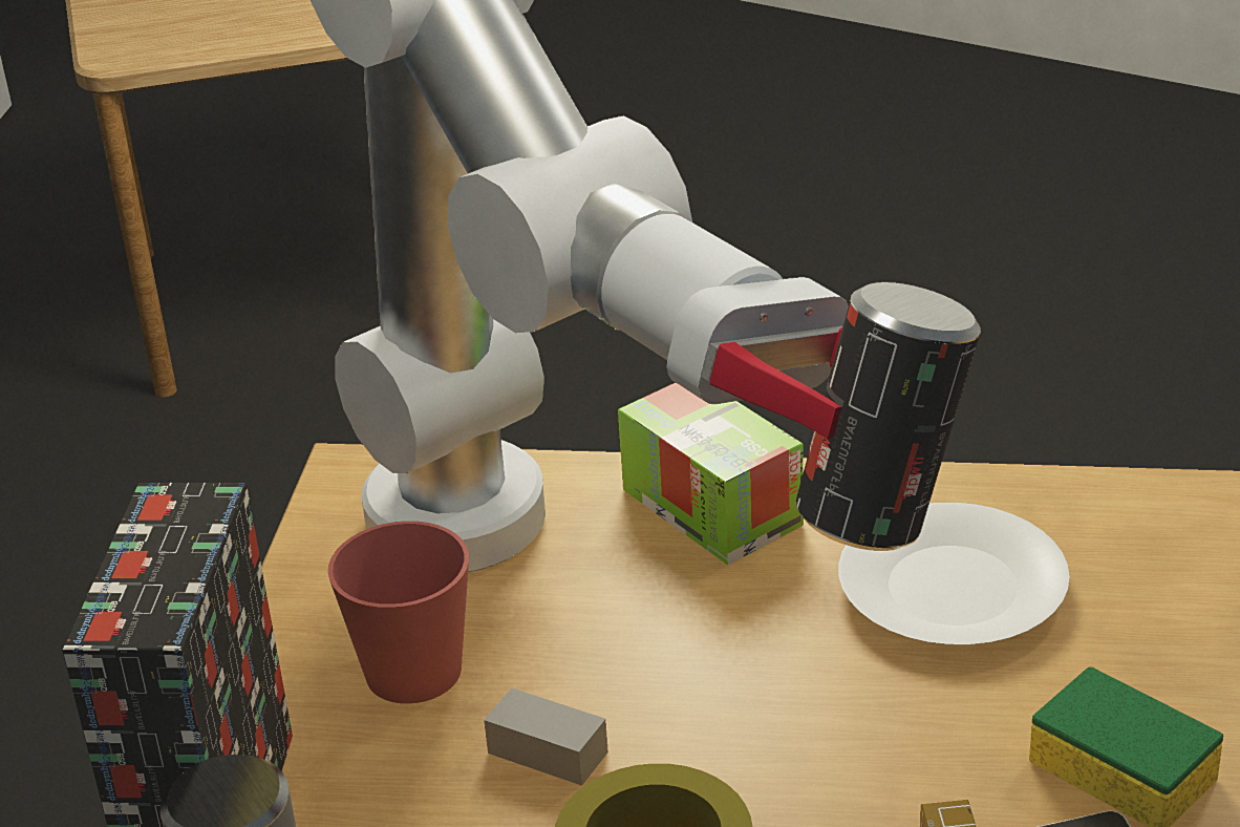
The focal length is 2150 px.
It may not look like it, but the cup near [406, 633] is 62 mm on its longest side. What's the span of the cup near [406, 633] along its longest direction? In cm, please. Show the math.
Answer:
Physical span ≈ 6.2 cm (given)
There's nothing to calculate: the length is 6.2 cm.
